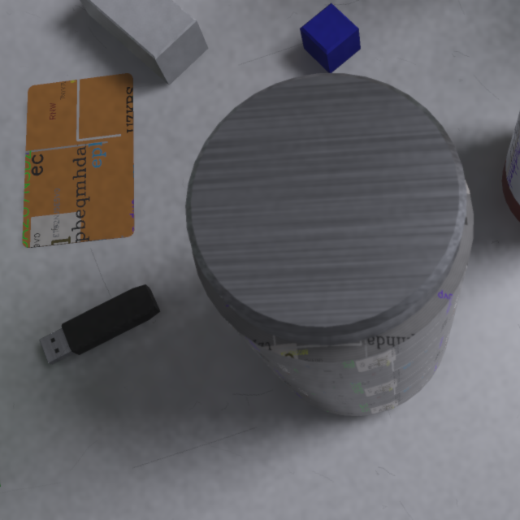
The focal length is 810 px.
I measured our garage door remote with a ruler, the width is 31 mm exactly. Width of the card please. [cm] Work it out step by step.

Distance from the camera ≈ 38.8 cm
Opposite edges: (25, 160), (133, 160)
Span in the image = 133 - 25 = 108 px
Physical span = distance from the camera × span in the image / focal length = 38.8 × 108 / 810 = 5.2 cm
